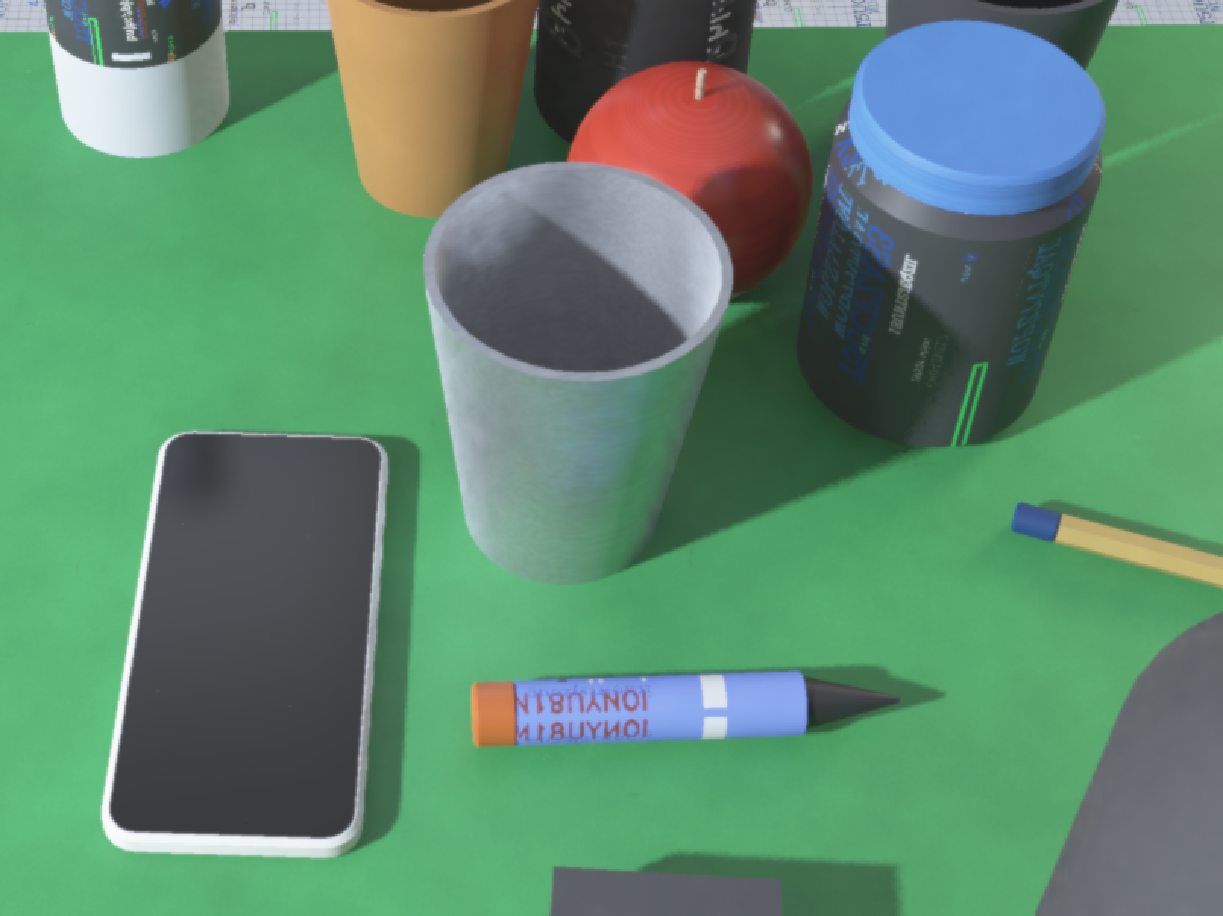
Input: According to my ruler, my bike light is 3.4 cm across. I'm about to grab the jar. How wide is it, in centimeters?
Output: 7.6 cm.
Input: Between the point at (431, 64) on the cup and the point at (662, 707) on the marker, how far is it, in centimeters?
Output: 22.1 cm.
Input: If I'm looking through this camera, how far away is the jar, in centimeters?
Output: 63 cm.
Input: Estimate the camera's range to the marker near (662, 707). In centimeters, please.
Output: 61.8 cm.
